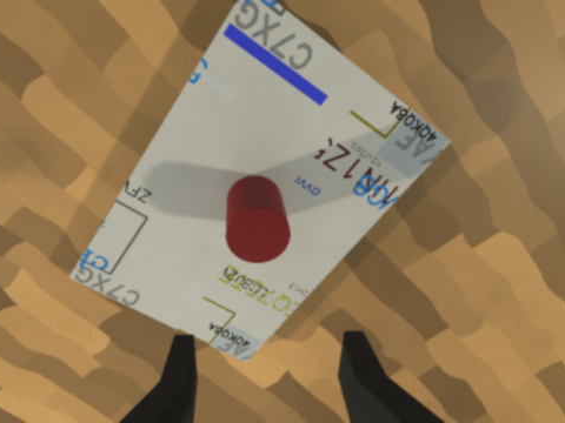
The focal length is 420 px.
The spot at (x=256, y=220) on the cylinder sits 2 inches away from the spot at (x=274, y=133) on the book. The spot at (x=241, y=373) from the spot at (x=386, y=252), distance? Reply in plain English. 5.5 inches
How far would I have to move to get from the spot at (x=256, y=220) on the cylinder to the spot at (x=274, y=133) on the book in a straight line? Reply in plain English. I get 2 inches.
